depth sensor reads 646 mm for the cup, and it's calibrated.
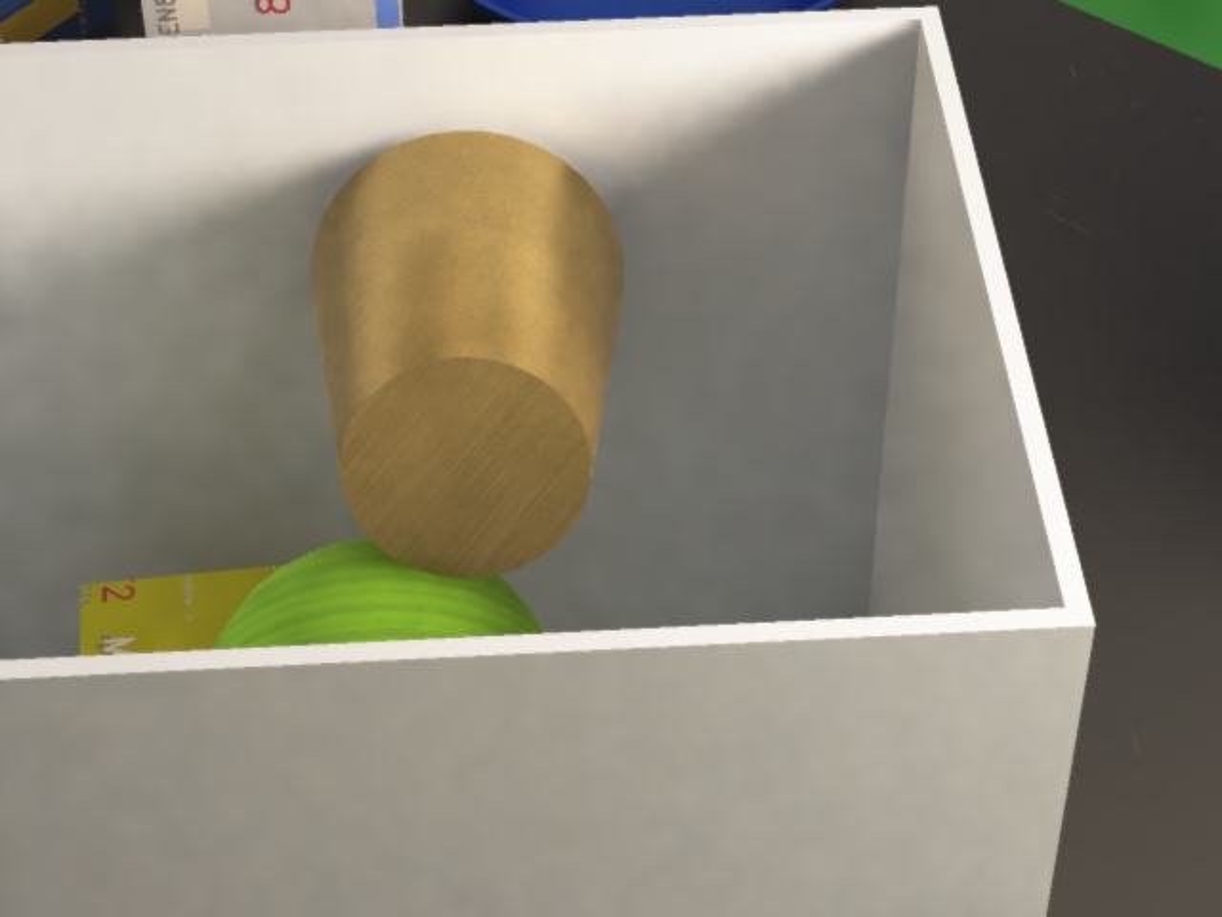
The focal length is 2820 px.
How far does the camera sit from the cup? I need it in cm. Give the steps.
Distance from the camera ≈ 64.6 cm (your figure)
No estimate is needed, so the answer is 64.6 cm.
